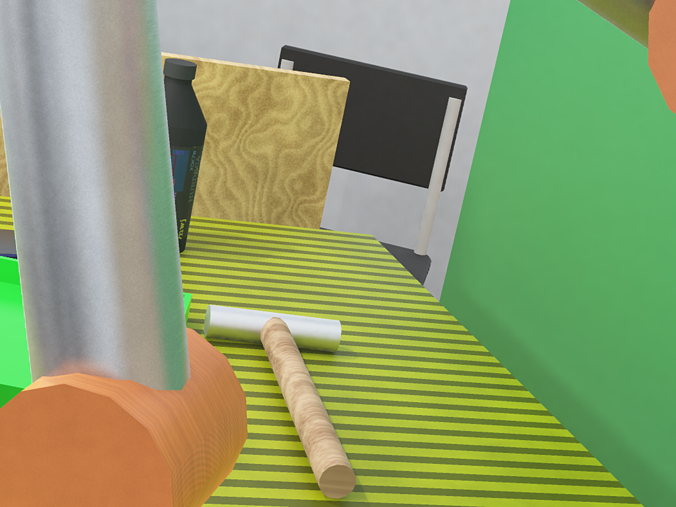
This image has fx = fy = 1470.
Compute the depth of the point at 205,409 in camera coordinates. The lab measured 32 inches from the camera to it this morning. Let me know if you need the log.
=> 32 inches
